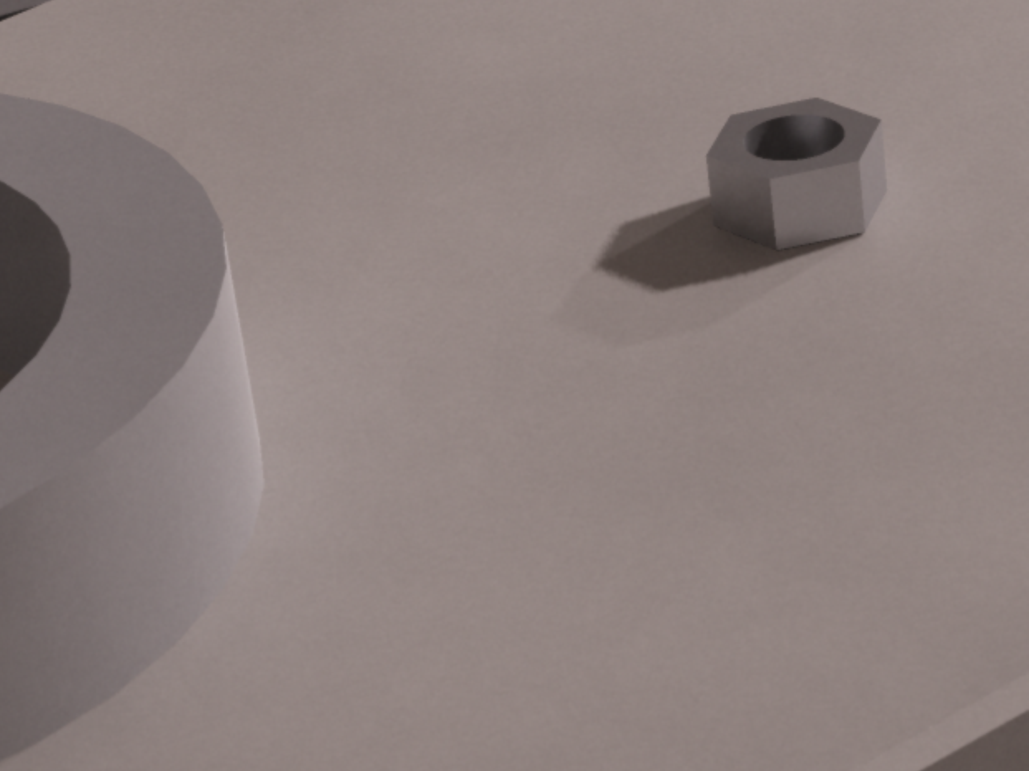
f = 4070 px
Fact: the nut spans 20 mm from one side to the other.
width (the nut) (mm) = 20
